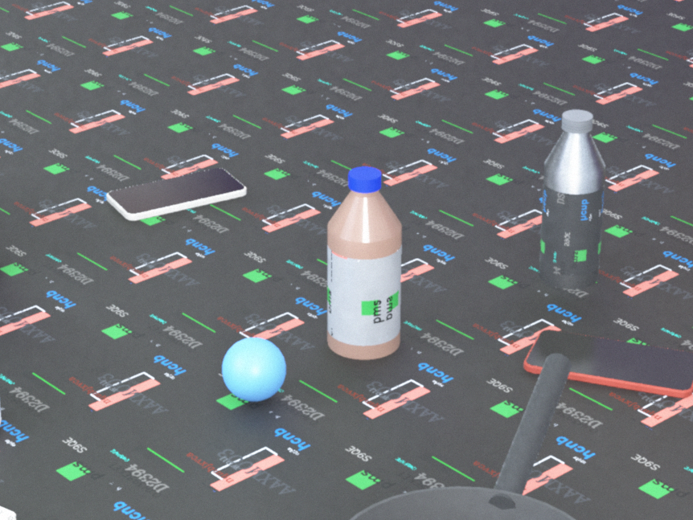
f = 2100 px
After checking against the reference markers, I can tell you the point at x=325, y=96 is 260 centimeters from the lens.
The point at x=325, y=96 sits 260 centimeters from the camera.
